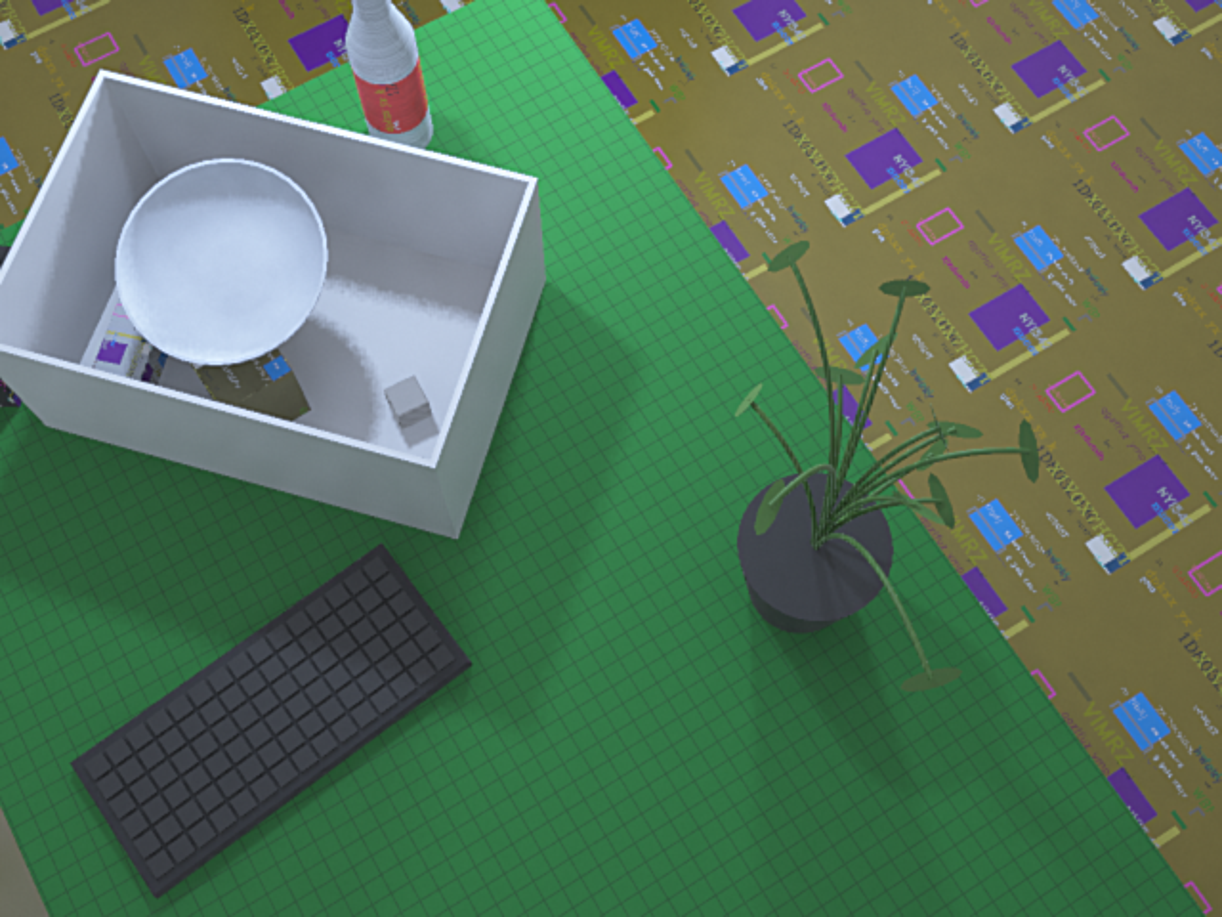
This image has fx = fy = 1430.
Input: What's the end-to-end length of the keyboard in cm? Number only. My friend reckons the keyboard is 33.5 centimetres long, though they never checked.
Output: 30
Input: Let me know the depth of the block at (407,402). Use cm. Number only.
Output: 122.8
